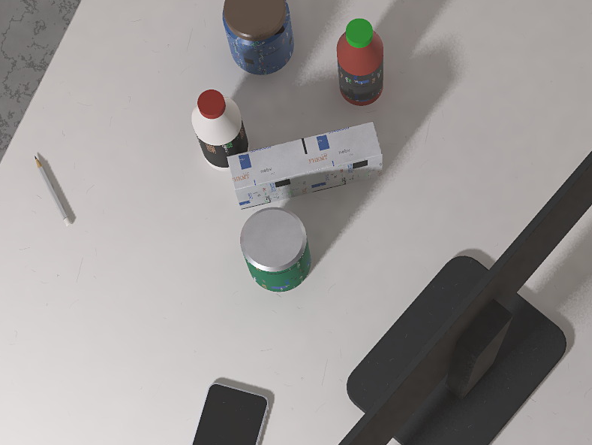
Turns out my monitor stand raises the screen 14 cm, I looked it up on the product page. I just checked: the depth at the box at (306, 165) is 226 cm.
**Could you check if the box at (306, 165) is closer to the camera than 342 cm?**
yes

